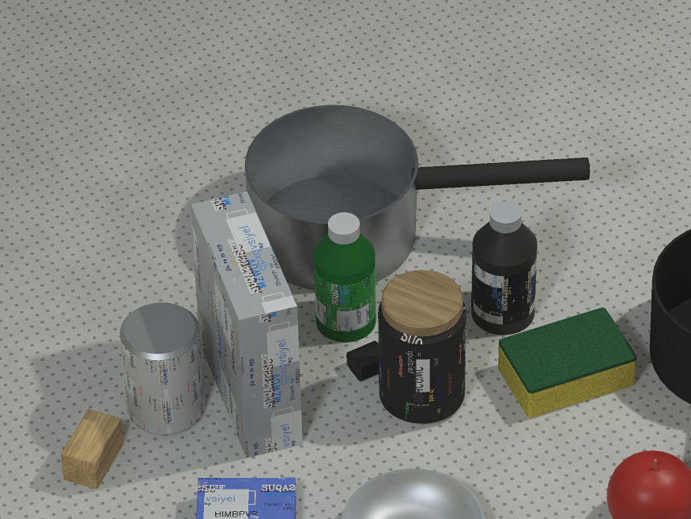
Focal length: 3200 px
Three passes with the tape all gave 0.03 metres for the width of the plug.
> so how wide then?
0.03 metres
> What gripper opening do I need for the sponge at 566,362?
0.08 metres
